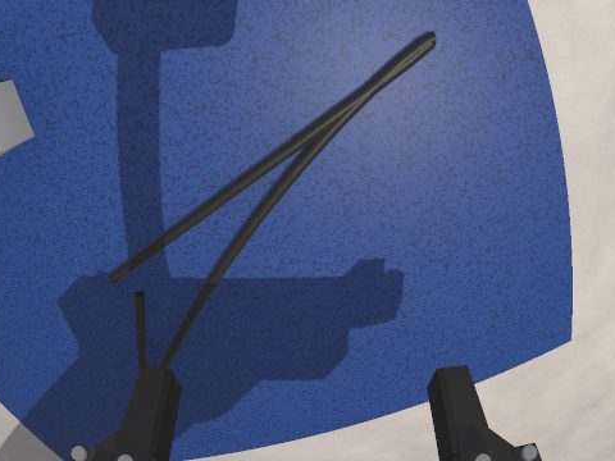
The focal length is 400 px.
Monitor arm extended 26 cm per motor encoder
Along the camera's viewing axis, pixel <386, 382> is 21.9 cm out.
